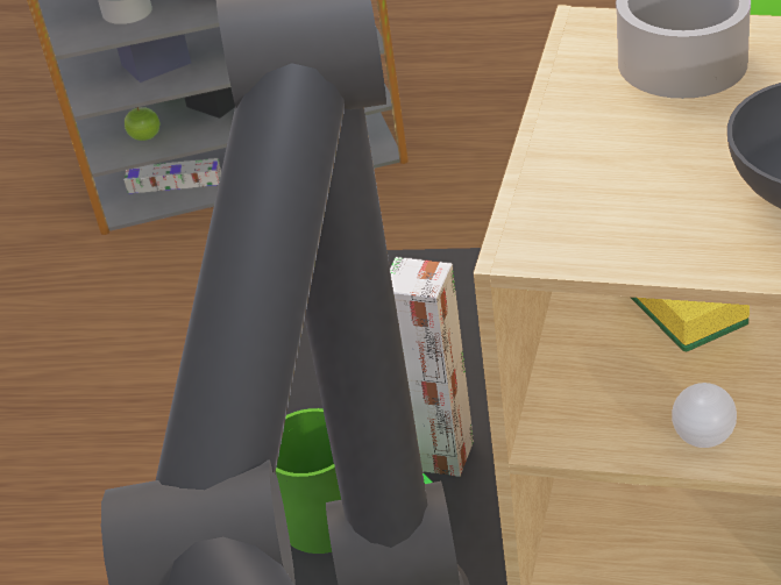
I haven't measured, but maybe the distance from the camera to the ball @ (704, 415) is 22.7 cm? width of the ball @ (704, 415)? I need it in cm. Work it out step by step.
Depth ~ 97.8 cm
Endpoints: (672, 415), (736, 415)
Size in the image = 736 - 672 = 64 px
Focal length ~ 1510 px
True size = depth * size in the image / focal length = 97.8 * 64 / 1510 = 4.1 cm
